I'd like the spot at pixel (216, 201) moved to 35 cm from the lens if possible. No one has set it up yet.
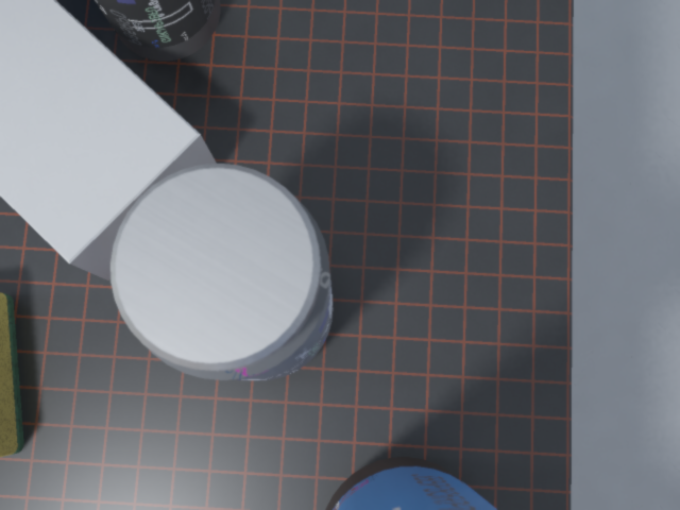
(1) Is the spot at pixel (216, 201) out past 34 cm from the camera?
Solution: No
